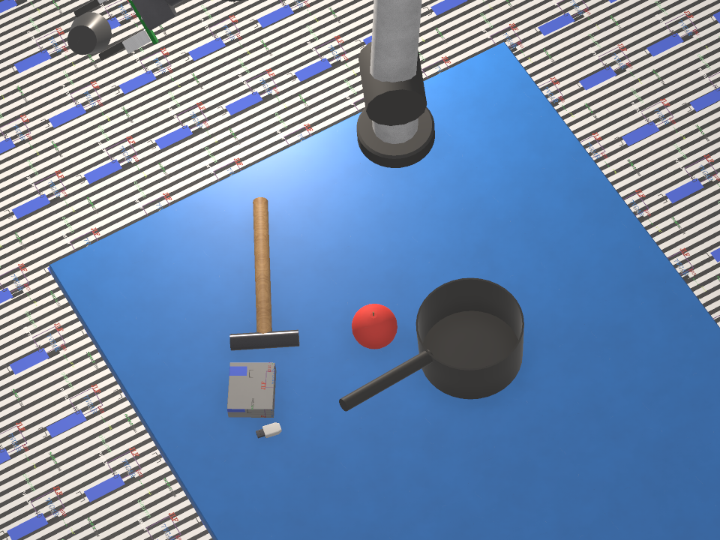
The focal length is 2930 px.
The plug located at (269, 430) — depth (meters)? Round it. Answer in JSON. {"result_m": 4.6}
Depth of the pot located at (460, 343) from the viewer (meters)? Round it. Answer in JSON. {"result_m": 4.7}
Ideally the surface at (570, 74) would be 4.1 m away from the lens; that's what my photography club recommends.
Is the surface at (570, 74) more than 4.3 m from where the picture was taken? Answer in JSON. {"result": true}
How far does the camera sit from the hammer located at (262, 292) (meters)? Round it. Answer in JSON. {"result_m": 4.7}
